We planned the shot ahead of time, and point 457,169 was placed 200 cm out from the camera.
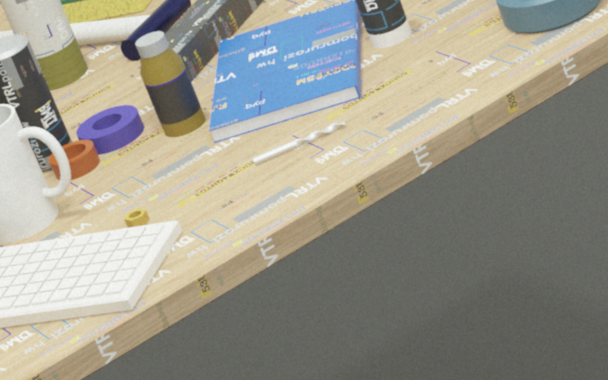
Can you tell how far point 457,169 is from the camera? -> 200 cm.
